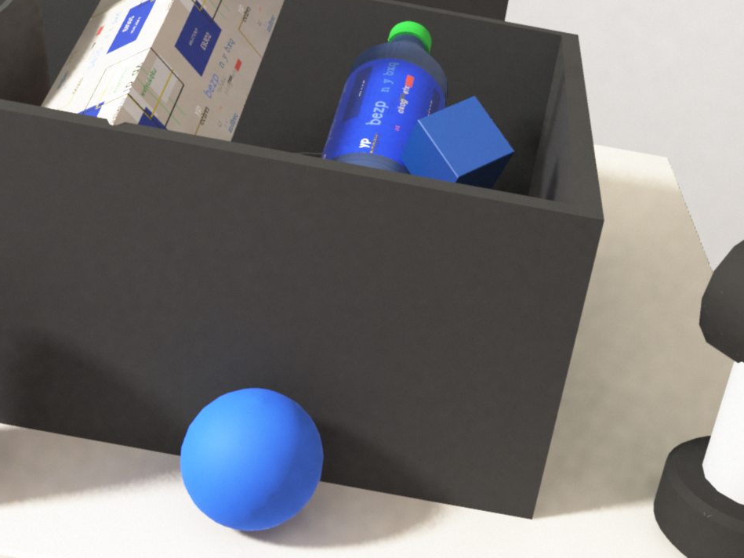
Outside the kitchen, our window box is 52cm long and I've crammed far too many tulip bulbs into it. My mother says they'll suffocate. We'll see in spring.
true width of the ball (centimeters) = 6.5
